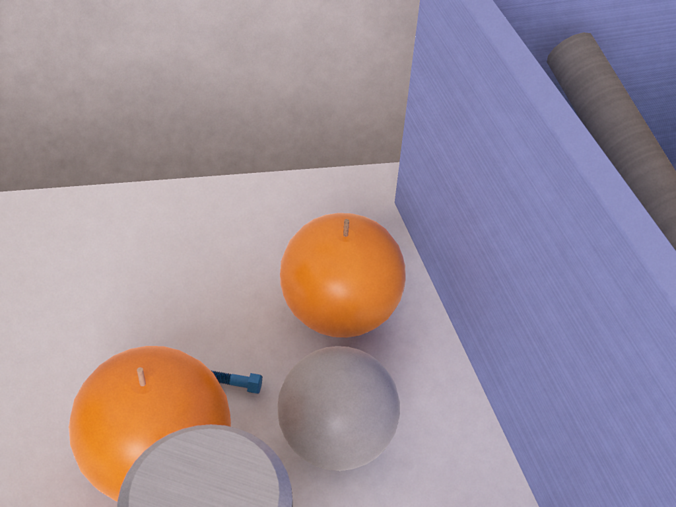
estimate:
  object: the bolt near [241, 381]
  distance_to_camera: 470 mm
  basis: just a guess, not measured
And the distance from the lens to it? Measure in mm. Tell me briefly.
Depth: 451 mm.

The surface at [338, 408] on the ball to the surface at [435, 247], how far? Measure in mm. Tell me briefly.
About 136 mm, straight-line.

